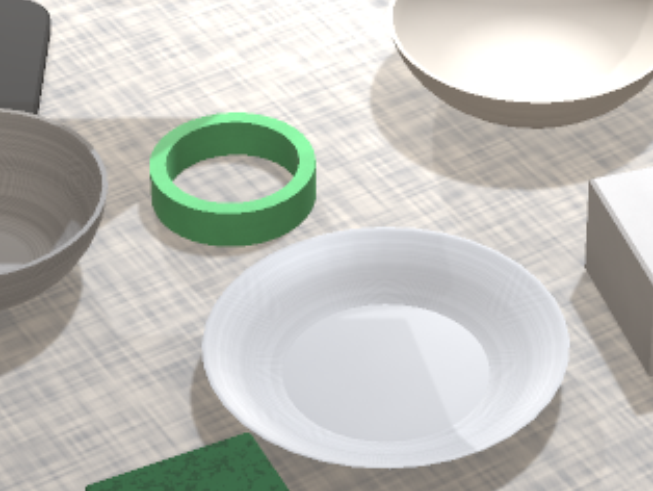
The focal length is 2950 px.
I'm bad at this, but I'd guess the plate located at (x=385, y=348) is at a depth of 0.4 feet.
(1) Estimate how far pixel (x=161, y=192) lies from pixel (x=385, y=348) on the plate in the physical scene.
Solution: around 0.6 feet
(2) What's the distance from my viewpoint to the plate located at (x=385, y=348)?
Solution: around 5.2 feet
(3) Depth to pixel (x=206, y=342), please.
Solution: around 5.1 feet
